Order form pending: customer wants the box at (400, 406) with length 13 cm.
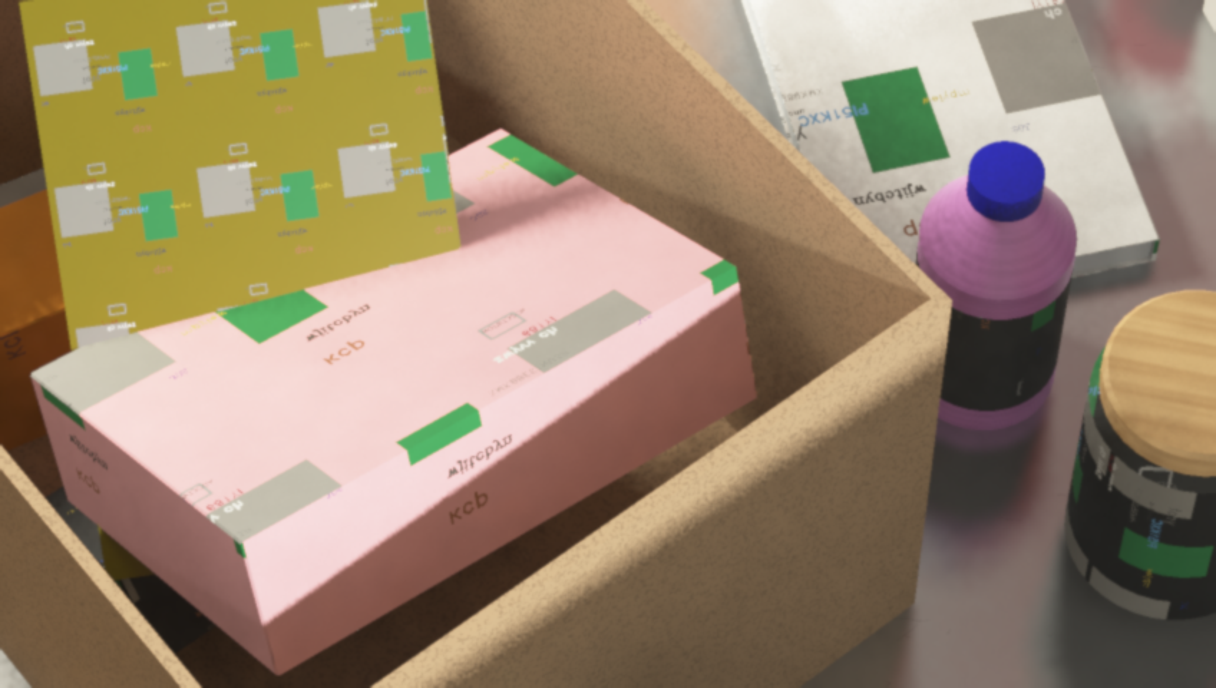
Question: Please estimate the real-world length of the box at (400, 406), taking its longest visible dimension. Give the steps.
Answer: Distance ≈ 133.0 cm
Edges: (119, 542), (694, 242)
Apparent size = sqrt((694 - 119)^2 + (542 - 242)^2) = 649 px
Focal length ≈ 3590 px
Real size = distance * apparent size / focal length = 133.0 * 649 / 3590 = 24.0 cm
